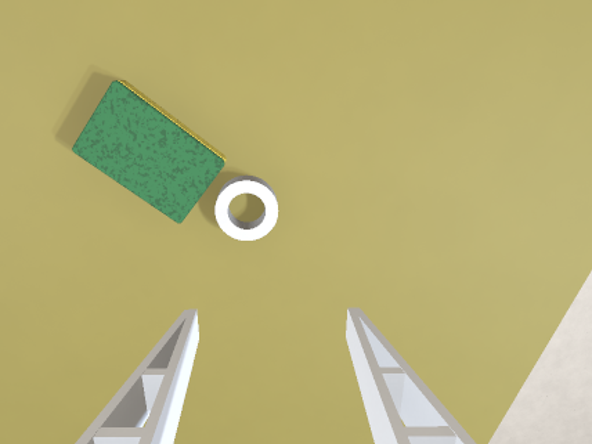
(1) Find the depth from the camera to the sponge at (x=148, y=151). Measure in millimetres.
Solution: 306 mm
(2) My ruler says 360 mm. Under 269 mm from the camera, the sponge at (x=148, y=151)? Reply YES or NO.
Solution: NO
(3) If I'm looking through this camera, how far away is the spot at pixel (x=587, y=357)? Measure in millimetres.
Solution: 1924 mm
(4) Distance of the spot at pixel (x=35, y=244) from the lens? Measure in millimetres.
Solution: 407 mm
